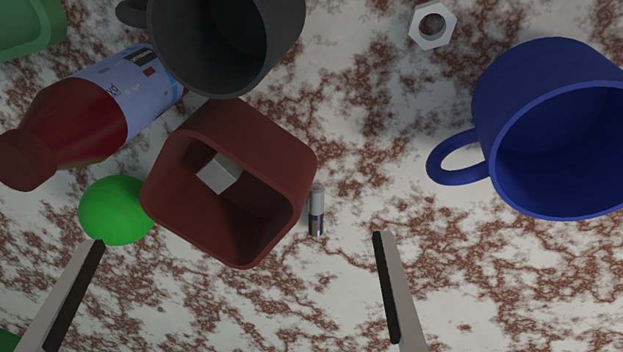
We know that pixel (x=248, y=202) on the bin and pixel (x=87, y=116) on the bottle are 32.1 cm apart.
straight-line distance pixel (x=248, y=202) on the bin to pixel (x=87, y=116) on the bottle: 32.1 cm
